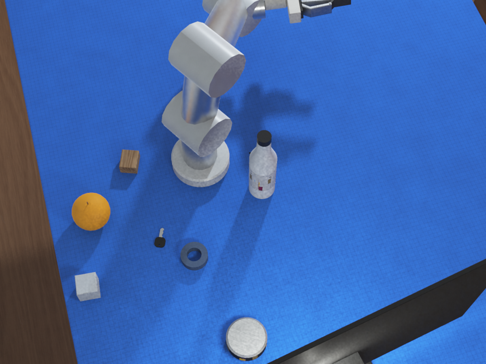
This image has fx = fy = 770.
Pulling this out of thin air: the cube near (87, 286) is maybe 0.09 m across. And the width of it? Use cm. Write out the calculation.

Depth ≈ 161.9 cm
Edge pixels: (76, 288), (98, 284)
Span in pixels = √((98 − 76)² + (288 − 284)²) = 22 px
Actual span = depth × span in pixels / focal length = 161.9 × 22 / 770 = 4.6 cm
